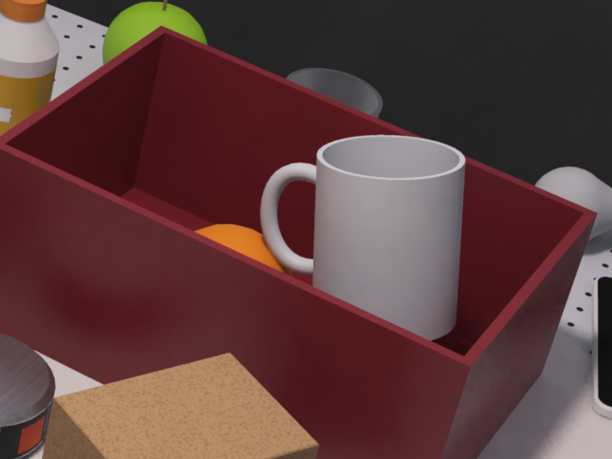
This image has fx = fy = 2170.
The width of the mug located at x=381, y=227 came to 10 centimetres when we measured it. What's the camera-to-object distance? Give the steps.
Real size = 10.0 cm (your figure)
Endpoints: (261, 229), (460, 240)
Apparent size = √((460 − 261)² + (240 − 229)²) = 199 px
Depth = focal length × real size / apparent size = 2170 × 10.0 / 199 = 109.0 cm
